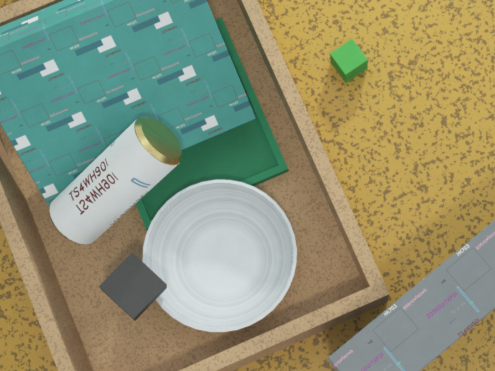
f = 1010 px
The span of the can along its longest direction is 14cm.
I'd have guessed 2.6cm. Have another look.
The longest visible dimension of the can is 14cm.
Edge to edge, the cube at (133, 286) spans 4.5cm.
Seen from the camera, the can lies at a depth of 89.4cm.
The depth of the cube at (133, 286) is 91cm.
